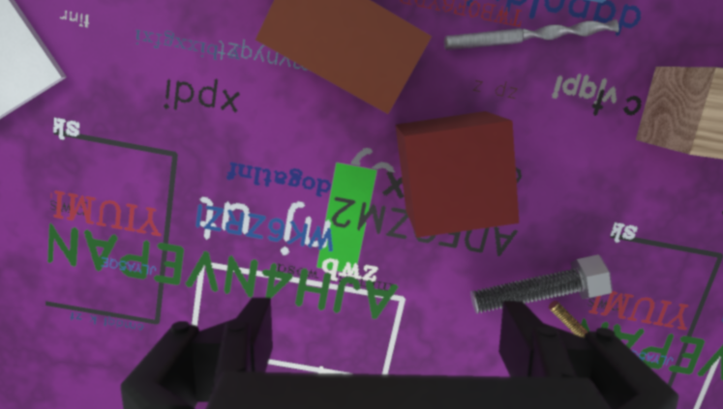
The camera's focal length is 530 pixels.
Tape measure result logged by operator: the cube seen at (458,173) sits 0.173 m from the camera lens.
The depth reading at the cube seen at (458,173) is 0.173 m.
